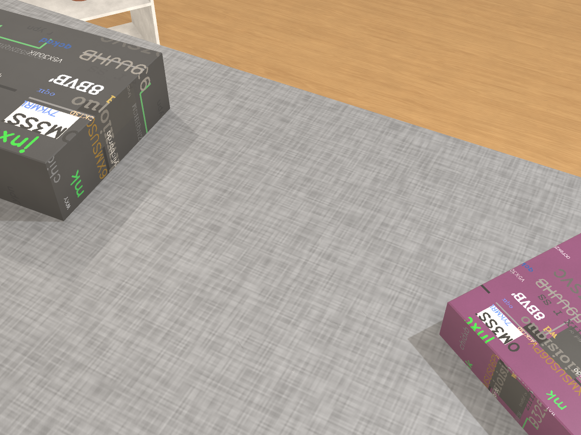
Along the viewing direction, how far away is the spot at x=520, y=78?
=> It's 2053 millimetres away.
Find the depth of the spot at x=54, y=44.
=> That's 603 millimetres.
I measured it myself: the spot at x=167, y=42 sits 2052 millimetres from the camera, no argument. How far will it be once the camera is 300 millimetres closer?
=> That would be 1752 millimetres.
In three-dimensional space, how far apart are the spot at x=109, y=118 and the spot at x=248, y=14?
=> Straight line: 1727 millimetres.
